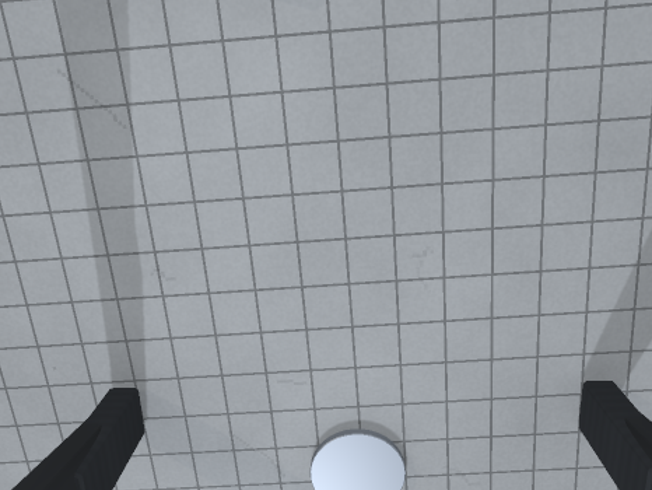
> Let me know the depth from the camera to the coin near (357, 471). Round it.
13 cm
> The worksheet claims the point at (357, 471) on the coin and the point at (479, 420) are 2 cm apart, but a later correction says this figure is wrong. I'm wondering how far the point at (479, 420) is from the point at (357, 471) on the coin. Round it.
3 cm
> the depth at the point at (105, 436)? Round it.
11 cm
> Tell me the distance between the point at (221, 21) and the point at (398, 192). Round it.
4 cm
